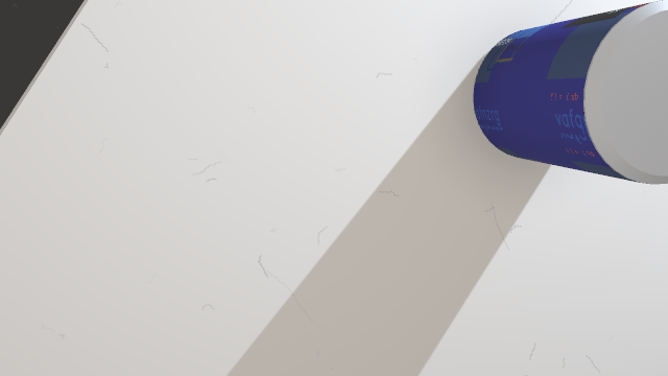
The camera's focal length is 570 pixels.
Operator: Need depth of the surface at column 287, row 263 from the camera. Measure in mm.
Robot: 322 mm
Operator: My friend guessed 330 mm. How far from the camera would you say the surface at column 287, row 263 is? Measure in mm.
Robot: 322 mm
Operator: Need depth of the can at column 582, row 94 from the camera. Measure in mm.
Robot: 227 mm
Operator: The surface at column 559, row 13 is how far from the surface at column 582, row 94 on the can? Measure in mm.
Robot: 127 mm
